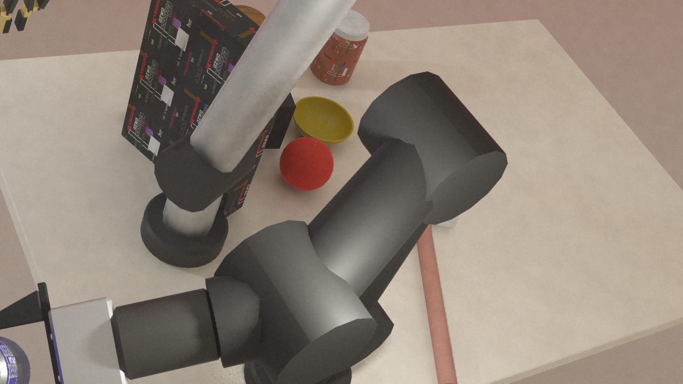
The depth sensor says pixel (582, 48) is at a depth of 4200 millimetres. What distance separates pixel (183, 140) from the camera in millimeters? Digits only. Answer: 1308
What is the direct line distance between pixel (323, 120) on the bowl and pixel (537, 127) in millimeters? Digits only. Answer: 481
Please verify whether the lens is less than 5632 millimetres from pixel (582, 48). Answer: Yes.
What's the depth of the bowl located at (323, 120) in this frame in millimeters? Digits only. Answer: 1733
